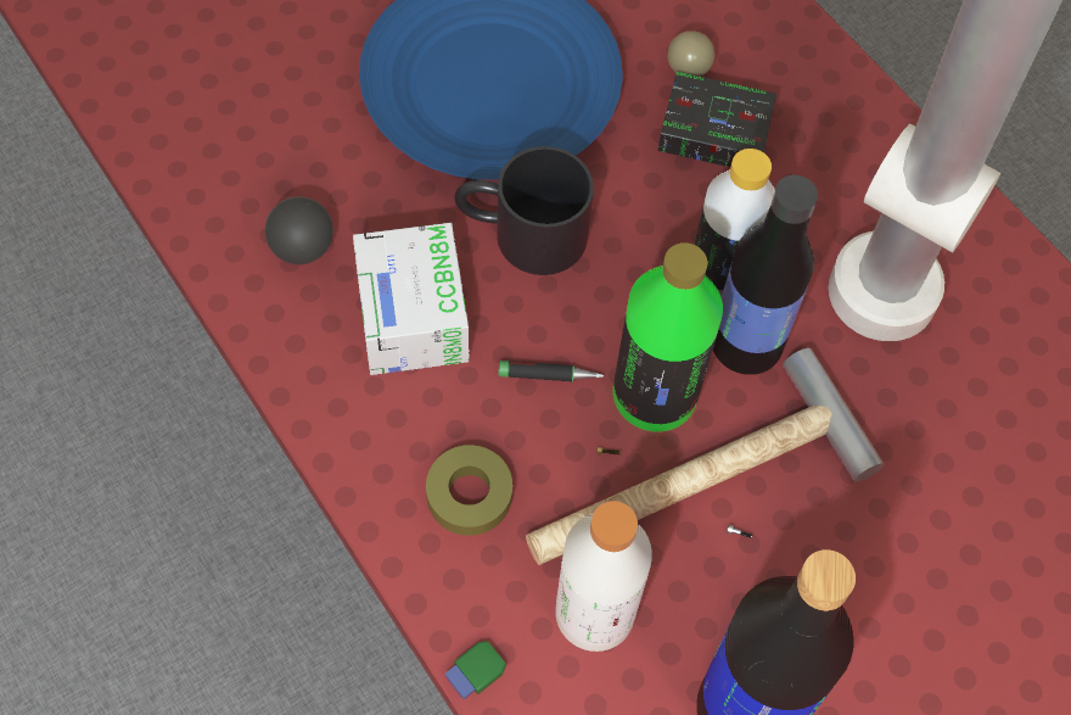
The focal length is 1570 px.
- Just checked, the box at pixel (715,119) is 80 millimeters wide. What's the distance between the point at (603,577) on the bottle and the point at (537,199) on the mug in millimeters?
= 370
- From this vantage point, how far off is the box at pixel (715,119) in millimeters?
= 1233
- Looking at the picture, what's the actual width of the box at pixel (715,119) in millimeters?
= 80
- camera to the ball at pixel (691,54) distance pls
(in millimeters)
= 1254
